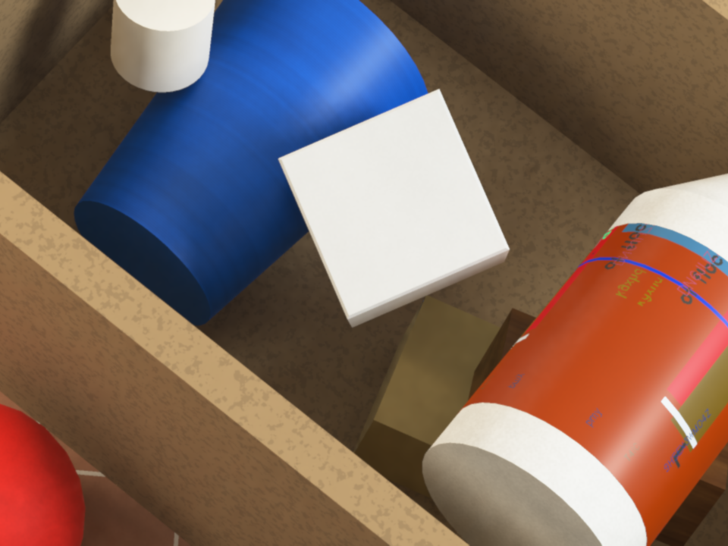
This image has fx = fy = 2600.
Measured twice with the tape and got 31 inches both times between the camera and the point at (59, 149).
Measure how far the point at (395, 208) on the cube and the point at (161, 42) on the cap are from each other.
around 3.3 inches
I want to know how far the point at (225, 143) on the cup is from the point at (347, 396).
around 3.7 inches
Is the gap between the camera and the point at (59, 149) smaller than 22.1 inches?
no
